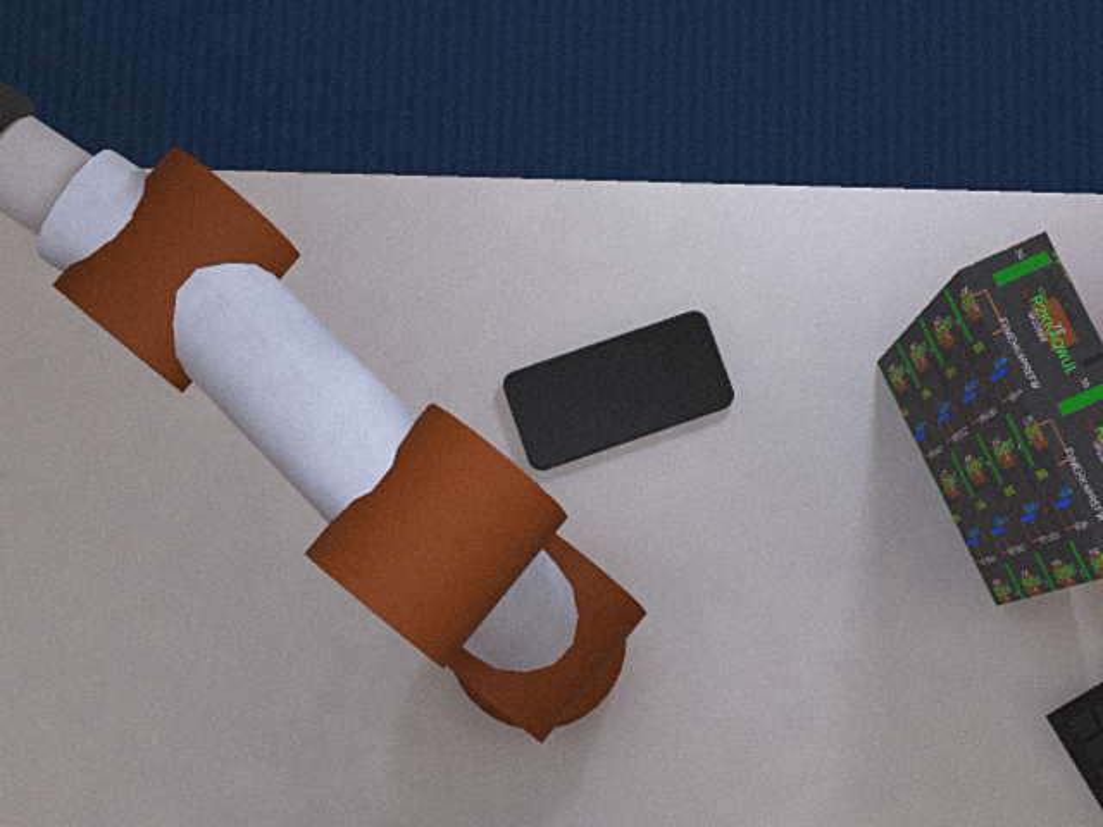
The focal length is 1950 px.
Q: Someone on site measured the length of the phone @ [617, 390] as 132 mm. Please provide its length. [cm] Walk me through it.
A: Actual span = 13.2 cm, as given
No estimate is needed, so the answer is 13.2 cm.
